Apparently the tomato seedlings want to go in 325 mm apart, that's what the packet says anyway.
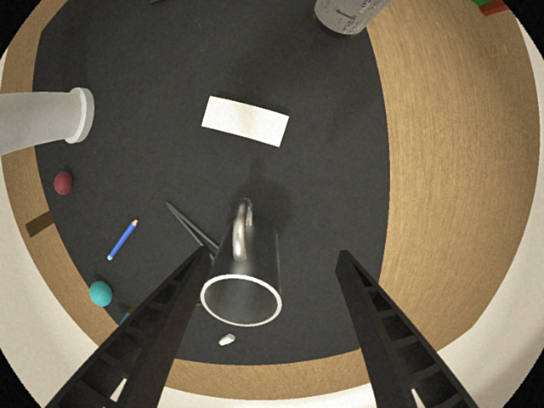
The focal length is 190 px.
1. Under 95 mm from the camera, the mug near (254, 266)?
no
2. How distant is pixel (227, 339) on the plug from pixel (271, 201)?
Around 307 mm, point to point.
